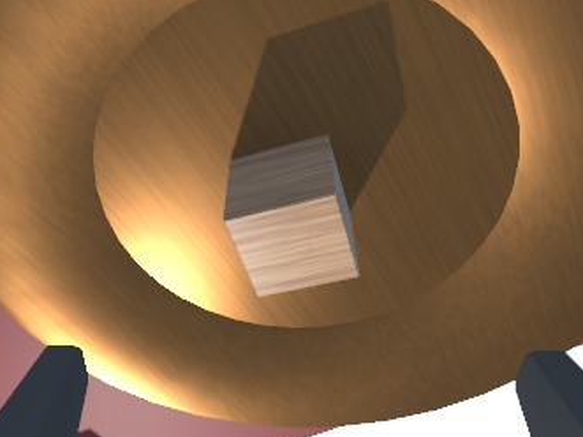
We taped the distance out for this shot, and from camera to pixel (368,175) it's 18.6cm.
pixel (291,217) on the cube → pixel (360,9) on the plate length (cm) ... 5.7
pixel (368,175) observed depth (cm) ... 18.6
